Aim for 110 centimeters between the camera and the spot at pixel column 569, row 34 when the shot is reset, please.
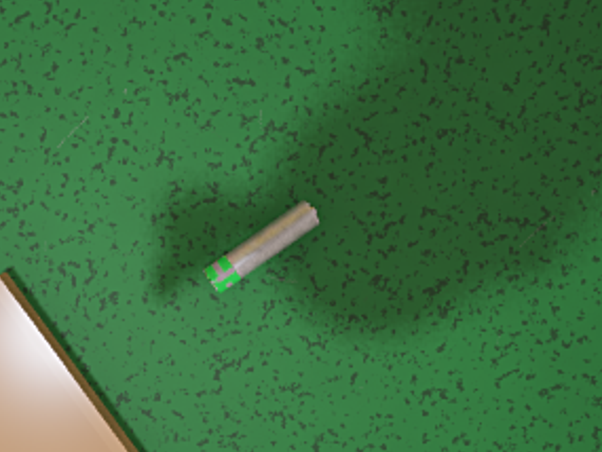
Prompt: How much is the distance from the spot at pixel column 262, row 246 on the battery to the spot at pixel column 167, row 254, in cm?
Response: 3.6cm

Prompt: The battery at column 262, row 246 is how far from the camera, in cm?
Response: 23.3cm

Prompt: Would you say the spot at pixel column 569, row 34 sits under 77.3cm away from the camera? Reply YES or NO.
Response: YES

